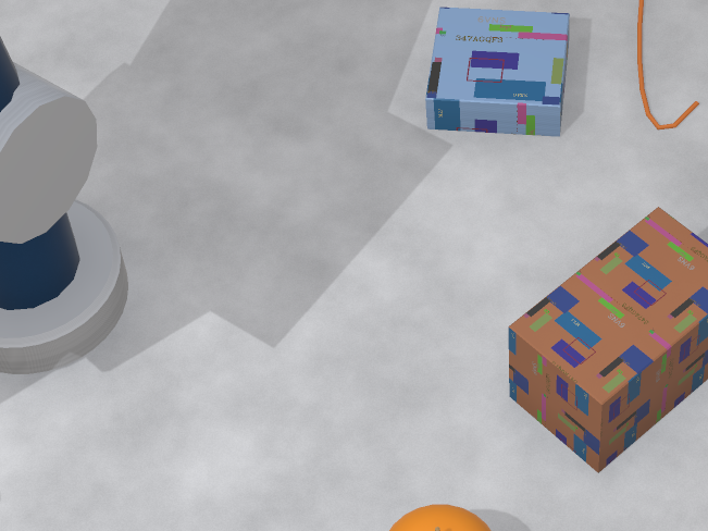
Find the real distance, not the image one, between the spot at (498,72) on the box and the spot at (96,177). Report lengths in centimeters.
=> about 26 cm
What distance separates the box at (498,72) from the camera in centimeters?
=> about 121 cm
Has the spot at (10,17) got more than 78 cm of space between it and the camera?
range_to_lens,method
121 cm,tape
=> yes
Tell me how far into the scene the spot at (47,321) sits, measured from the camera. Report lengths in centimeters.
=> about 103 cm
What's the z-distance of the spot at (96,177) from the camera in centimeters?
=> about 113 cm
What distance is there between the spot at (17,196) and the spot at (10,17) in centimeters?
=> about 30 cm
